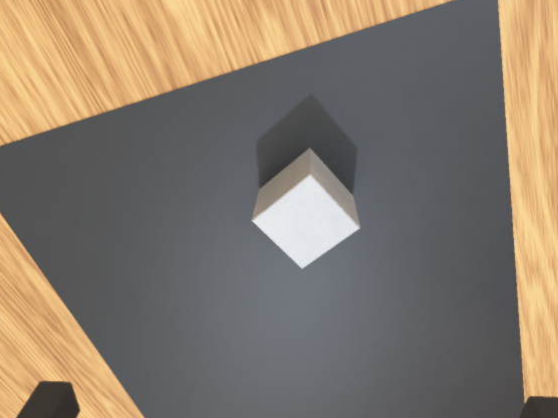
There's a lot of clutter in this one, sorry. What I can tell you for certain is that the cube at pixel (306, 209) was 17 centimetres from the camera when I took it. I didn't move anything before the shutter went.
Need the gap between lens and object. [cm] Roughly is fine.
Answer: The depth is 17 centimetres.
